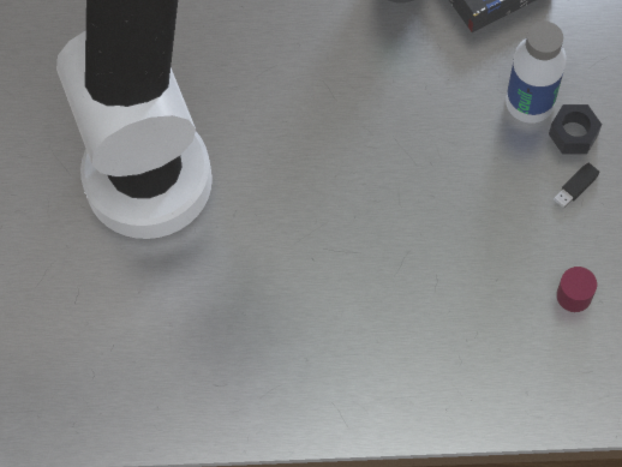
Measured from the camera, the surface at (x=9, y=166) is 128 cm away.
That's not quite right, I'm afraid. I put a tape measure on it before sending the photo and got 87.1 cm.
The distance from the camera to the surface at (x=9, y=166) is 87.1 cm.
